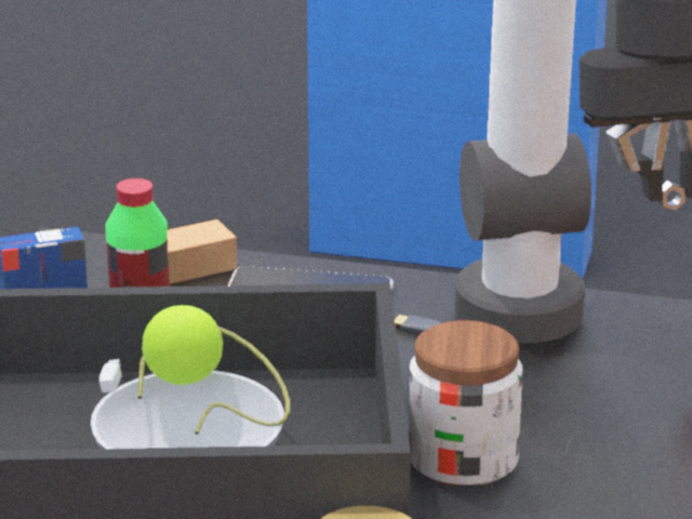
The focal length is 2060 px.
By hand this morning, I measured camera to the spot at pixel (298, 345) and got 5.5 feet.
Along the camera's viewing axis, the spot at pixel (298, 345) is 5.5 feet out.
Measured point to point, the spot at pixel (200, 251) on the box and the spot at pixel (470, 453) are 1.4 feet apart.
